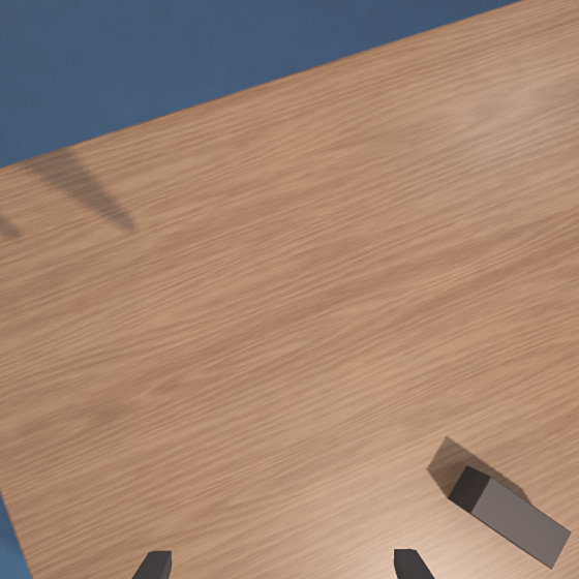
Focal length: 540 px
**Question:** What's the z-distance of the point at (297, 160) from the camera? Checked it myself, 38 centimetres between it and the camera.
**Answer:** 38 centimetres.

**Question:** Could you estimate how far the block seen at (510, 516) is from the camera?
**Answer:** 33.9 centimetres.

